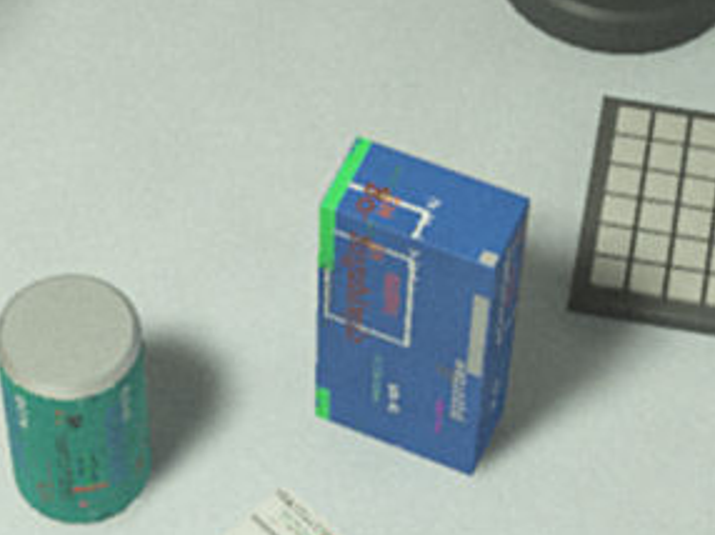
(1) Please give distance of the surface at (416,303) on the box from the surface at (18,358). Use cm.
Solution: About 18 centimetres apart.
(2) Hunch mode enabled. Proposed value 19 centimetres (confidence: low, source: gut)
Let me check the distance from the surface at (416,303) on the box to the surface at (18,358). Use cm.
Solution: It's about 18 centimetres.
